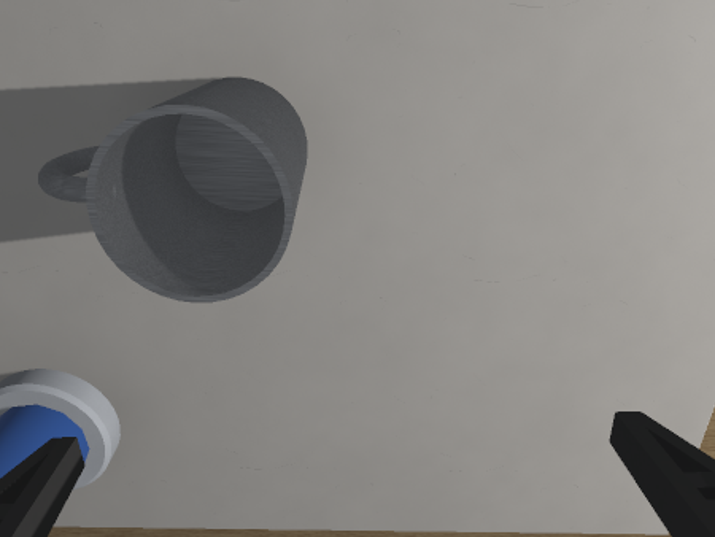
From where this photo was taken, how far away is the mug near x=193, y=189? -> about 30.8 cm
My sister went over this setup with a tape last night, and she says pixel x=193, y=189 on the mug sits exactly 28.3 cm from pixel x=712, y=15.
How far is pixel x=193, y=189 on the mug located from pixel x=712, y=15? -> 28.3 cm
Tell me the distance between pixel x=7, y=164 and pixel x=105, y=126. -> about 6.2 cm
